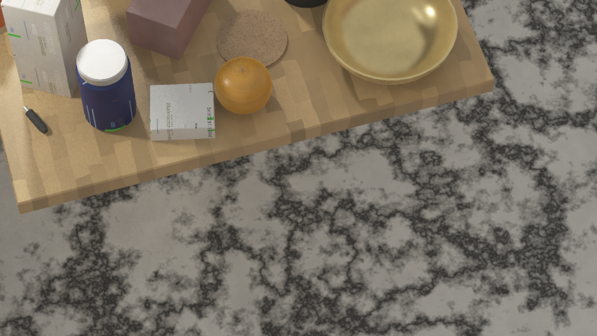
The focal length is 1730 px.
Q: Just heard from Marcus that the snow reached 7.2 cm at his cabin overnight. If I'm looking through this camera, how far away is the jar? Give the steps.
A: Actual size ≈ 6.9 cm
Endpoints: (79, 90), (132, 79)
Size in the image = sqrt((132 - 79)^2 + (90 - 79)^2) = 54 px
Depth = focal length * actual size / size in the image = 1730 * 6.9 / 54 = 221.1 cm
